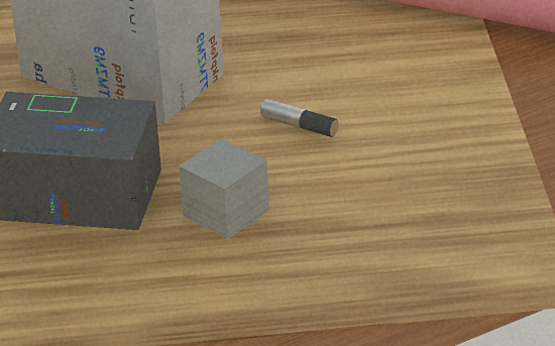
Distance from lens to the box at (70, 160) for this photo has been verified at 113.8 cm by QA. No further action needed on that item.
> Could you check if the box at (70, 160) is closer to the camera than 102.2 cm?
Nope.
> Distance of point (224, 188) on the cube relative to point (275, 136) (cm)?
11.8
